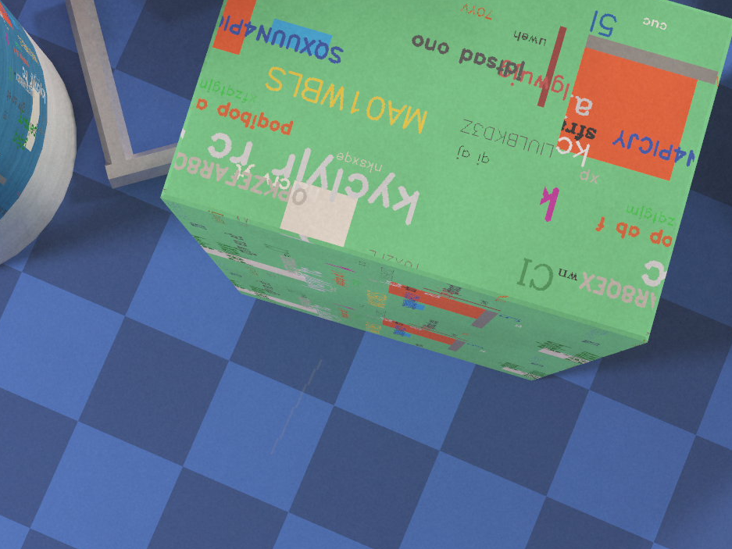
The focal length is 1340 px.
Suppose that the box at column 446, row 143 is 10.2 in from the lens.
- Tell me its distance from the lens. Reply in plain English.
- 10.2 in, going by the figure you gave.
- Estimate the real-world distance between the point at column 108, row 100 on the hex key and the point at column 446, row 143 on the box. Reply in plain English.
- 7.9 in
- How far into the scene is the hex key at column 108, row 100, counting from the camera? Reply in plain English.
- 17 in.
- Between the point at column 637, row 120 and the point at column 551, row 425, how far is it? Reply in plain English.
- 7.3 in
